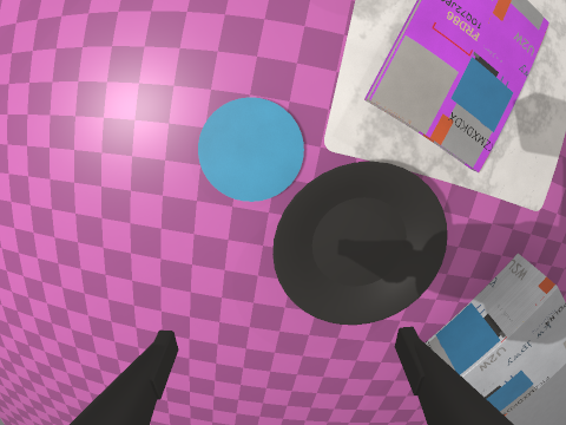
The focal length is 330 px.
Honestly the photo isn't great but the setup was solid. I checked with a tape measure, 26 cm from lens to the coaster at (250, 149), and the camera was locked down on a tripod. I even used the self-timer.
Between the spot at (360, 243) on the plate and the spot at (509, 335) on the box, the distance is 18 cm.
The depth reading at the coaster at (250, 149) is 26 cm.
